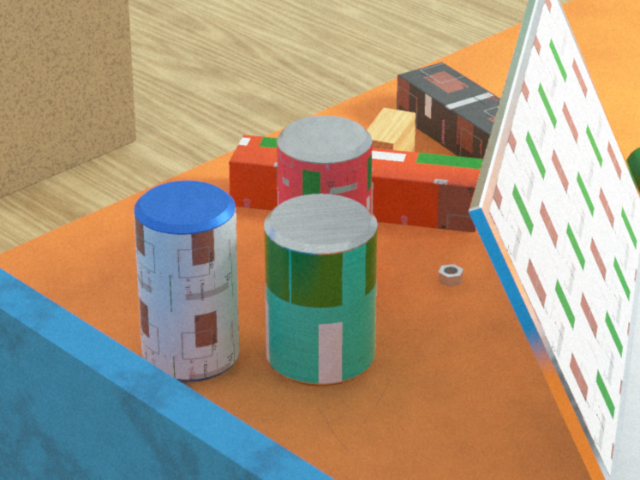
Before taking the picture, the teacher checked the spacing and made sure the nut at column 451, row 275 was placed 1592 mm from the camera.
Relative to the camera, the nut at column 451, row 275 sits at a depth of 1592 mm.
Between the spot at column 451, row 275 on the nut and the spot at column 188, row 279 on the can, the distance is 258 mm.
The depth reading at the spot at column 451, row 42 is 3865 mm.
